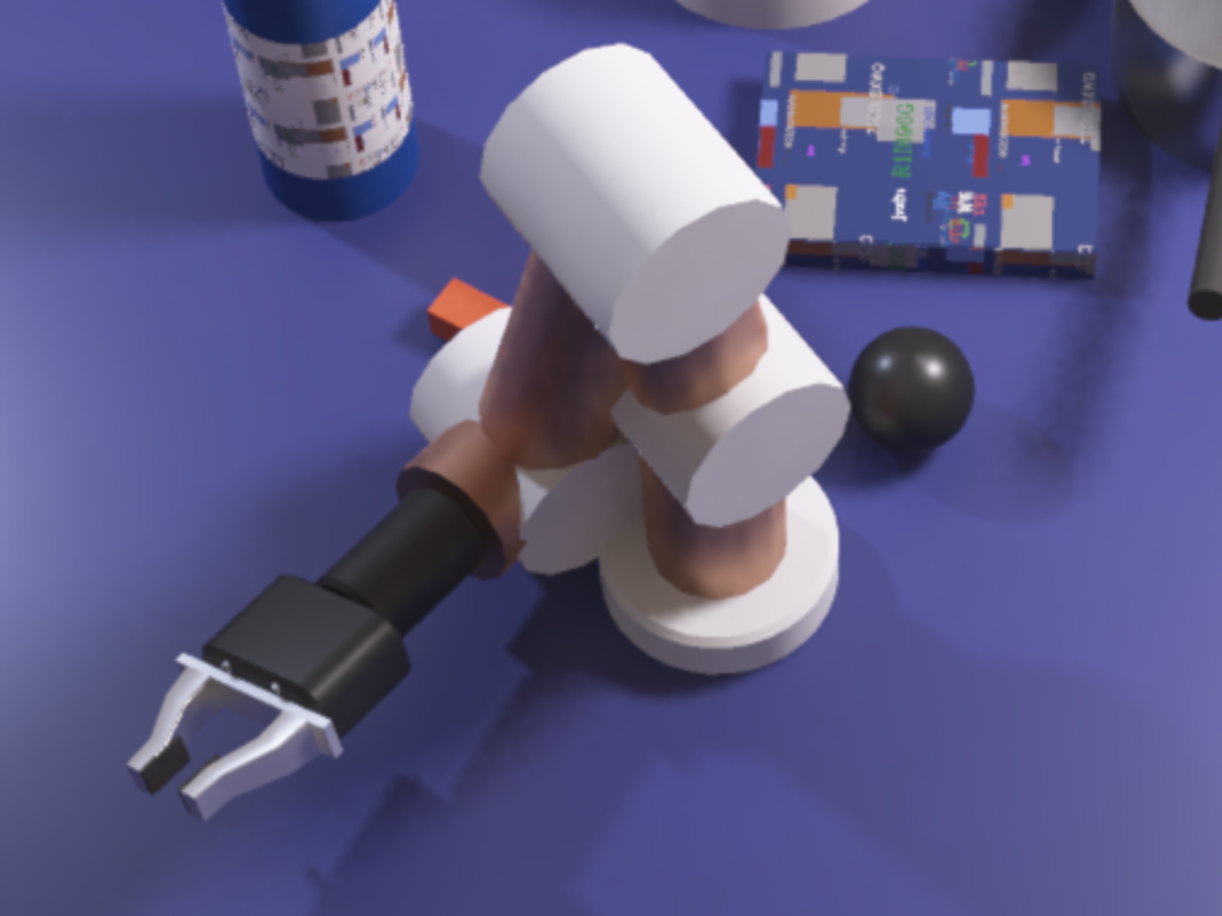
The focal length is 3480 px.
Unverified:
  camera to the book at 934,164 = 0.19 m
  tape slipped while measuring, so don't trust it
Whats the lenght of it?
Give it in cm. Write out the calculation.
Distance from the camera ≈ 190.7 cm
Edges: (756, 158), (1096, 172)
Span in the image = sqrt((1096 - 756)^2 + (172 - 158)^2) = 340 px
Real span = distance from the camera * span in the image / focal length = 190.7 * 340 / 3480 = 18.6 cm
